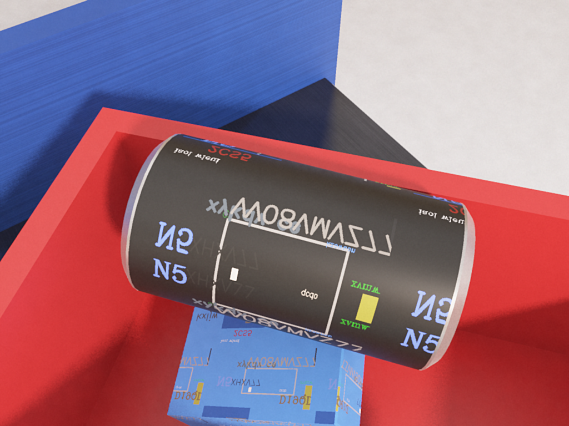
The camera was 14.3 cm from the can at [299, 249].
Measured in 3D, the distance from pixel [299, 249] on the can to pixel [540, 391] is 15.2 cm.
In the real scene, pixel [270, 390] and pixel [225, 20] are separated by 18.5 cm, point to point.
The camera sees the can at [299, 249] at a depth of 14.3 cm.
